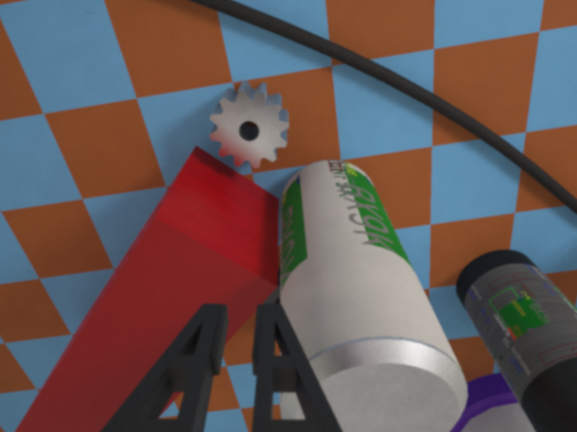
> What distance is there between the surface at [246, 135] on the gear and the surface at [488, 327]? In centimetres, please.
16.4 centimetres
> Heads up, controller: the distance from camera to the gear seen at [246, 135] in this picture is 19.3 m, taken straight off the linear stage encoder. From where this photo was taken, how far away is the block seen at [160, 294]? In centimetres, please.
16 centimetres
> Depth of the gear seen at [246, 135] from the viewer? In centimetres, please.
19.3 m can't be right. It looks like about 19.3 centimetres.
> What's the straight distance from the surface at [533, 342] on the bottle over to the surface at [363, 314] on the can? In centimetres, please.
12.8 centimetres
